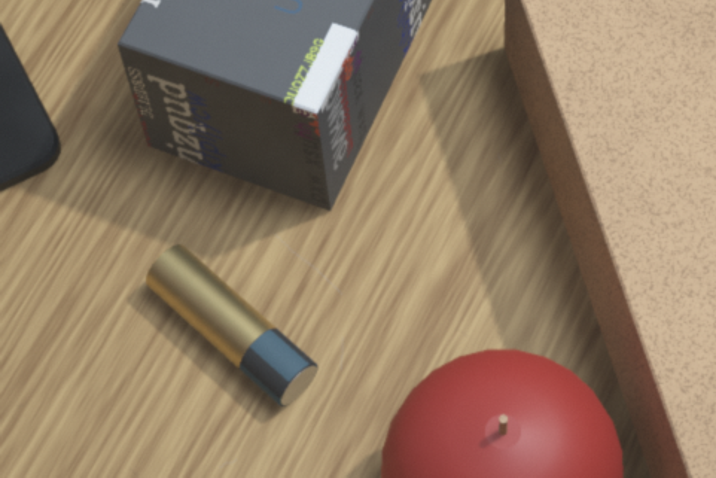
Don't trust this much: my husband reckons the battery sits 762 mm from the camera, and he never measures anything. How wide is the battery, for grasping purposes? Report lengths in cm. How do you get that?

Depth ~ 66.4 cm
Edge pixels: (213, 344), (249, 304)
Span in pixels = sqrt((249 - 213)**2 + (344 - 304)**2) = 54 px
Focal length ~ 2000 px
True span = depth * span in pixels / focal length = 66.4 * 54 / 2000 = 1.8 cm
